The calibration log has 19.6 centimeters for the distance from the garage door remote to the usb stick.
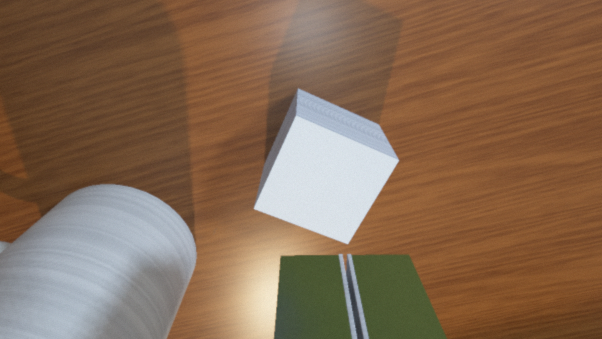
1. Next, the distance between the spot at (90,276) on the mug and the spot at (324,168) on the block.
9.7 centimeters
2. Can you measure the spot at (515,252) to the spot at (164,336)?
19.2 centimeters
